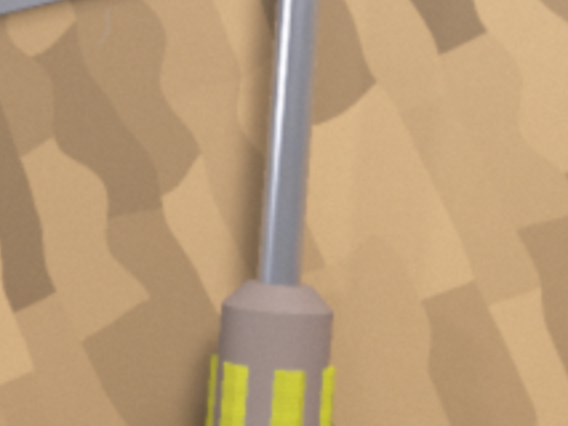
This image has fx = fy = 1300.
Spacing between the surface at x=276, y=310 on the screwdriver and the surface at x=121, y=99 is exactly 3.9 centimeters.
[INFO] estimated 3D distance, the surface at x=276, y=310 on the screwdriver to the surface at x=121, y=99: 3.9 centimeters
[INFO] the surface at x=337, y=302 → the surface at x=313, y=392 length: 1.7 centimeters
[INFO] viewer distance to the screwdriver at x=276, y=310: 16.2 centimeters
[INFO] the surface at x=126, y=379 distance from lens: 18 centimeters
